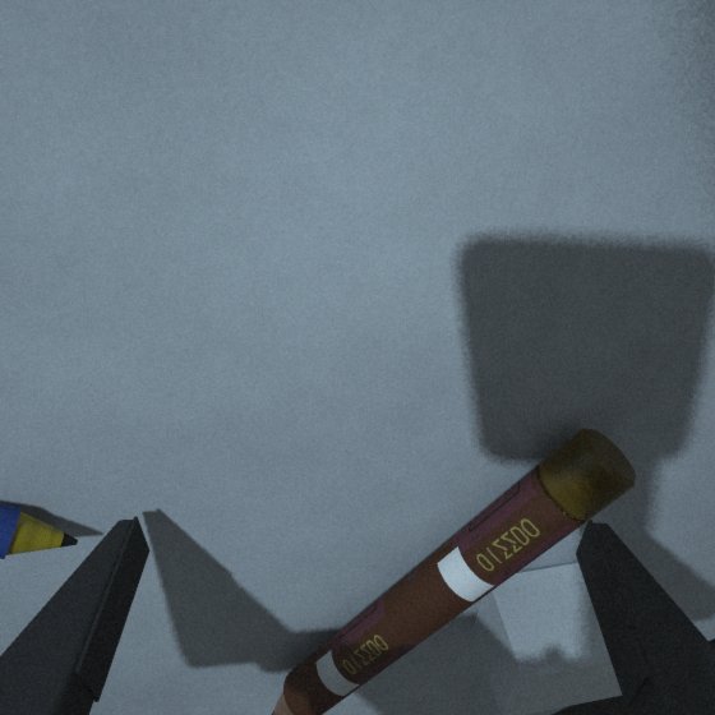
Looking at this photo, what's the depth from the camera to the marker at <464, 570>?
13.6cm from the camera.
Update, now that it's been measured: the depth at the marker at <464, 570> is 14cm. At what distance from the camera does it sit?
I'll go with the given 14cm.
